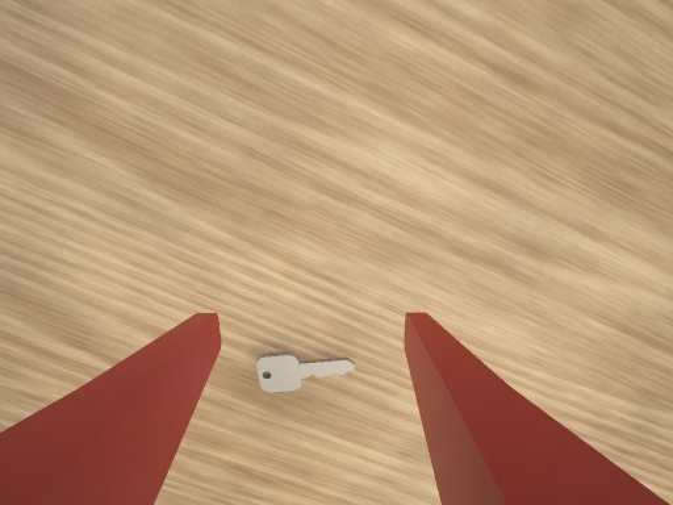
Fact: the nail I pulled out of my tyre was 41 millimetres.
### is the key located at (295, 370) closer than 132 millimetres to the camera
nope

